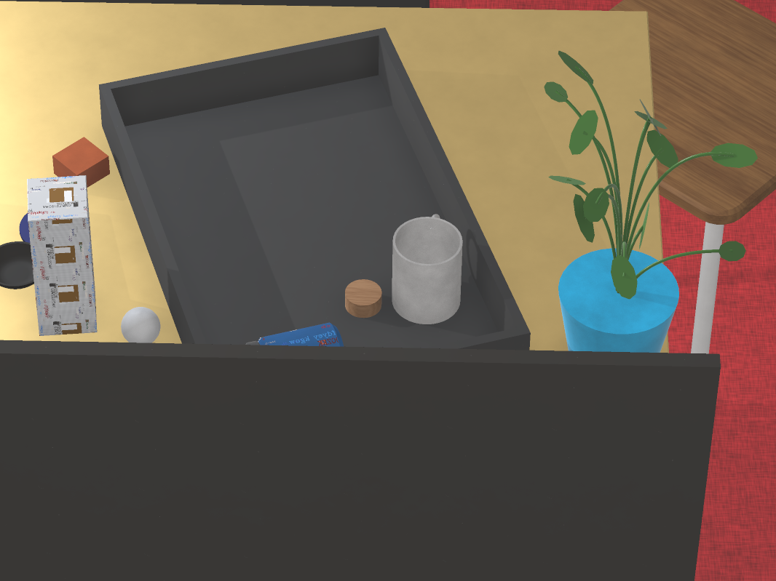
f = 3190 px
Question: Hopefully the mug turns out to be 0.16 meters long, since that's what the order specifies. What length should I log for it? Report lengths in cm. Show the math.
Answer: Depth ≈ 402.9 cm
Endpoints: (426, 324), (427, 217)
Span in the image = √((427 - 426)² + (324 - 217)²) = 107 px
Real span = depth · span in the image / focal length = 402.9 · 107 / 3190 = 13.5 cm
